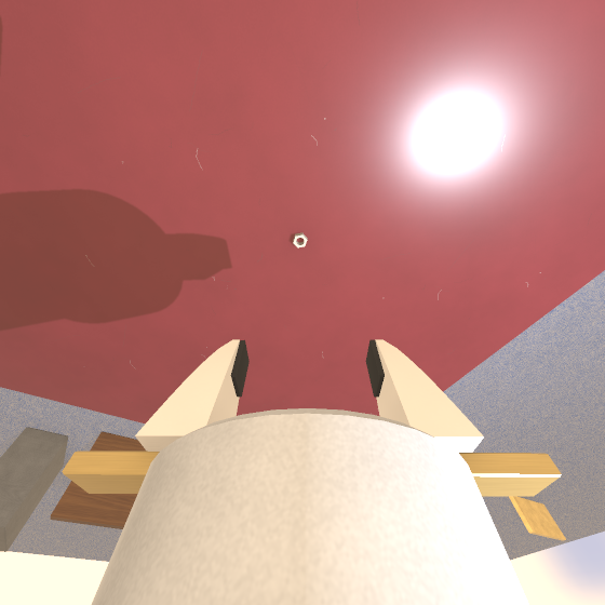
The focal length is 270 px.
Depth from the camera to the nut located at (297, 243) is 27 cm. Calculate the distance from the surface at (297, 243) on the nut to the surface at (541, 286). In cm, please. 28.5 cm
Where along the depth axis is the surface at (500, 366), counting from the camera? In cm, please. 171.8 cm
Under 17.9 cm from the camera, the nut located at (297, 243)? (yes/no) no
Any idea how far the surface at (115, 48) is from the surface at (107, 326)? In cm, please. 27 cm
